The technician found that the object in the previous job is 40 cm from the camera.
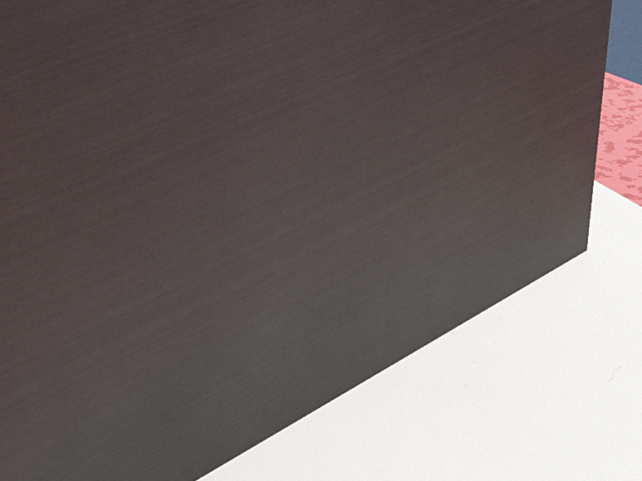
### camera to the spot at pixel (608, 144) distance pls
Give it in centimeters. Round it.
approximately 71 cm

